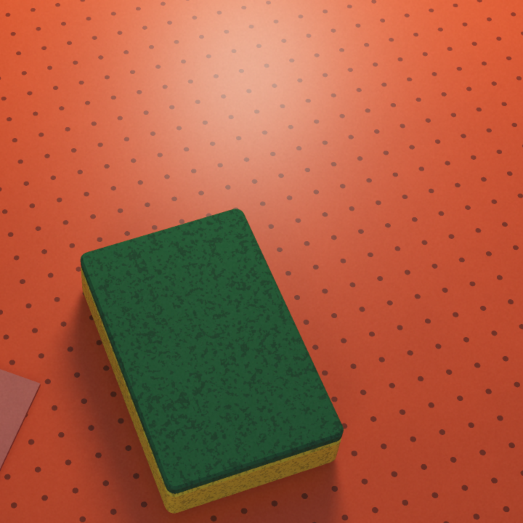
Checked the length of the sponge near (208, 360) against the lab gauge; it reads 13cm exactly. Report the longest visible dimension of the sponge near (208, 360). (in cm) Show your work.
Physical size ≈ 13.0 cm, as given
There's nothing to calculate: the length is 13.0 cm.
